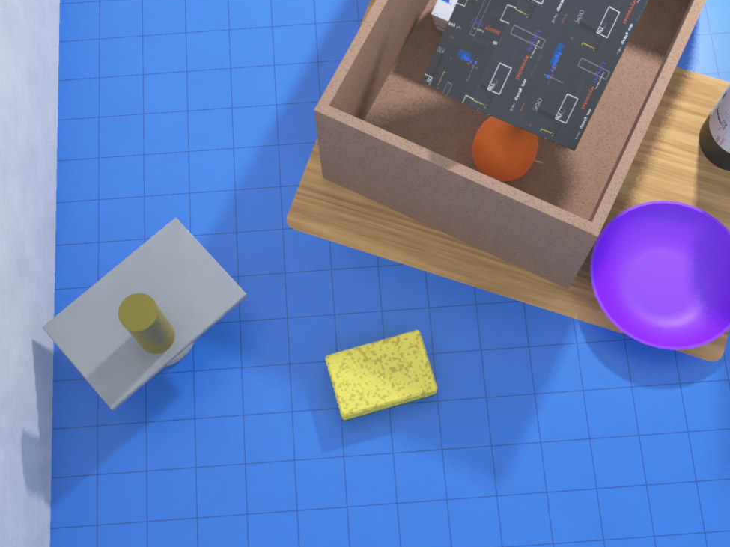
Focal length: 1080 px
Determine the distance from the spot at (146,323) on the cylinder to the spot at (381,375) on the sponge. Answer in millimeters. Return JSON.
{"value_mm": 260}
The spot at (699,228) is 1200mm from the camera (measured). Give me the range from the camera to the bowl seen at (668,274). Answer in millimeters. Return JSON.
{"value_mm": 1199}
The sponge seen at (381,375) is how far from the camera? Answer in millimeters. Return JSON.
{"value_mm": 1142}
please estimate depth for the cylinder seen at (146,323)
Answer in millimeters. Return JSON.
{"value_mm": 1011}
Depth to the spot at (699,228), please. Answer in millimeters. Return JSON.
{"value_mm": 1200}
